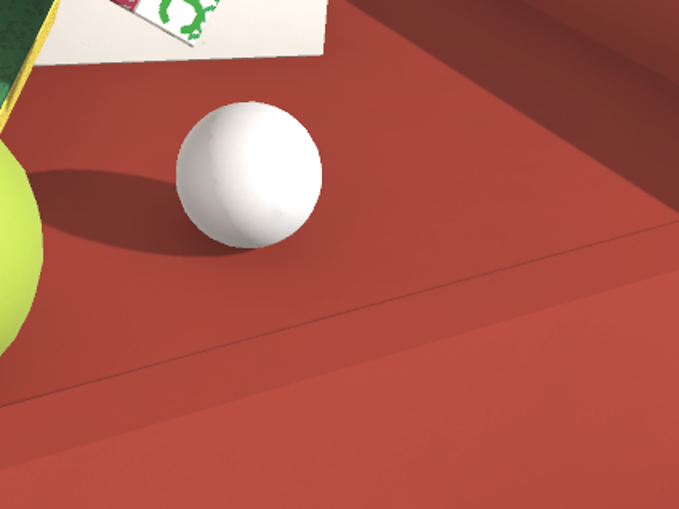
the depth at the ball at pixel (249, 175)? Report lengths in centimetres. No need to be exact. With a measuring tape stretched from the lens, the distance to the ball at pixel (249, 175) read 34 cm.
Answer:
34 cm
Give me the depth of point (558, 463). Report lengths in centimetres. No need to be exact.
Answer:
Approximately 24 cm
